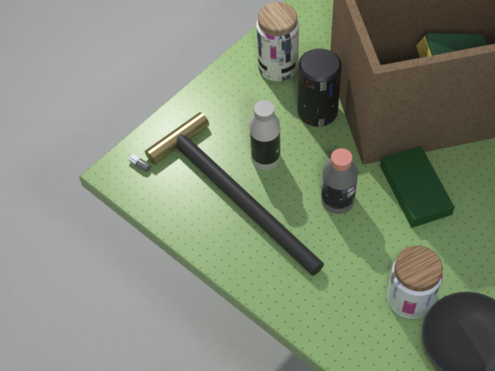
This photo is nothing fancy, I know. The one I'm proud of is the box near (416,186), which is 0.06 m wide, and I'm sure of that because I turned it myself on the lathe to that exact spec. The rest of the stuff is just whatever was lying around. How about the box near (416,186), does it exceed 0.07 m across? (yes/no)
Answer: No.
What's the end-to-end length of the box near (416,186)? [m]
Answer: 0.1 m.
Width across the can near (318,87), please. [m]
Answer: 0.05 m.
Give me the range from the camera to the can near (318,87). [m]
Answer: 1.11 m.
